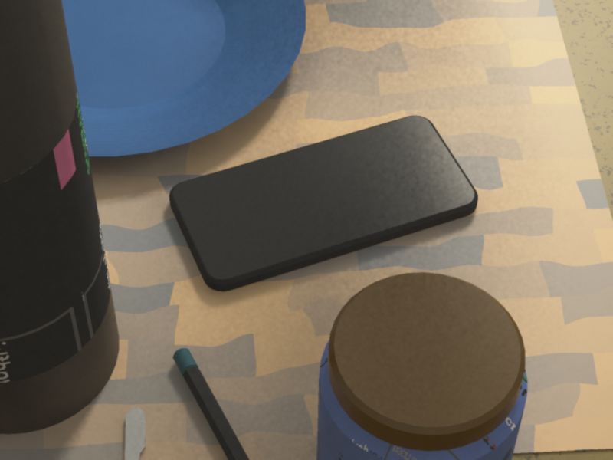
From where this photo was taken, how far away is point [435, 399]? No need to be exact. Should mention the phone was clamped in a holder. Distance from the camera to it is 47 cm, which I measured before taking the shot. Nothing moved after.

47 cm

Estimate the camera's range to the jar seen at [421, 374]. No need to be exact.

48 cm

